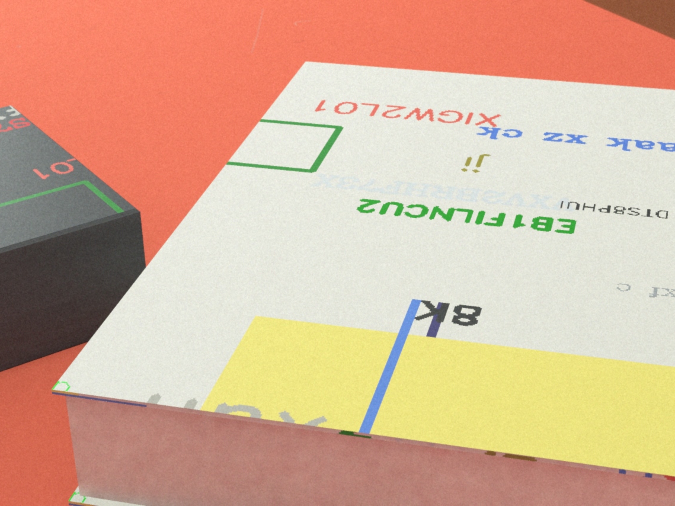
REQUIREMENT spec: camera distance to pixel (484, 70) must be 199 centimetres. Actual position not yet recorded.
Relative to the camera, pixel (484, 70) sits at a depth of 45 centimetres.
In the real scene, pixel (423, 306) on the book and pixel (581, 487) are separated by 6 centimetres, point to point.
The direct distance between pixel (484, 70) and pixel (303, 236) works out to 18 centimetres.
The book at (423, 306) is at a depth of 26 centimetres.
